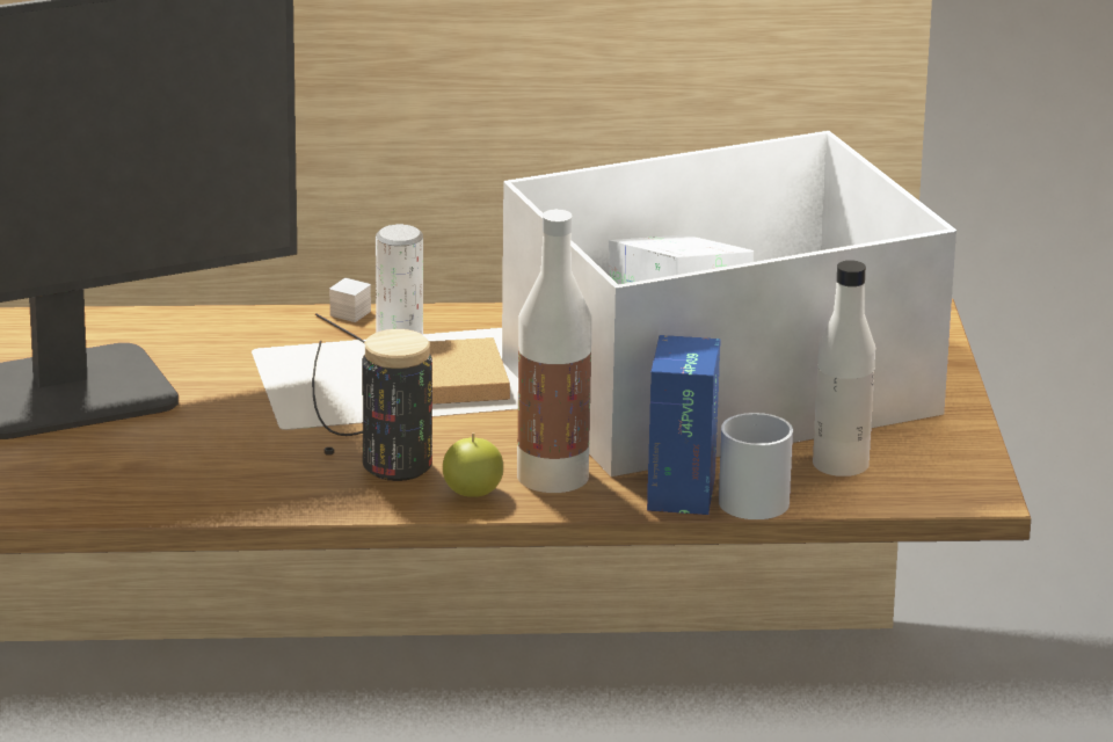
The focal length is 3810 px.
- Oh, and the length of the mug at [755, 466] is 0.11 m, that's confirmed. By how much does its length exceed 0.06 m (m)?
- 0.05 m
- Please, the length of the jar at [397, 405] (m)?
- 0.15 m
